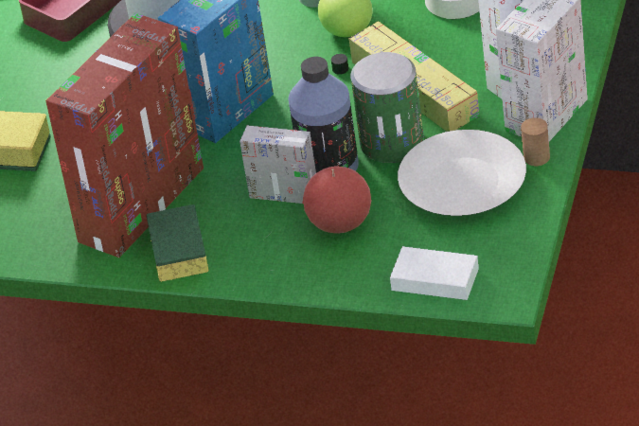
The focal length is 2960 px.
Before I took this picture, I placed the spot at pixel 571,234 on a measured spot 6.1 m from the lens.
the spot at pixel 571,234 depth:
6.1 m
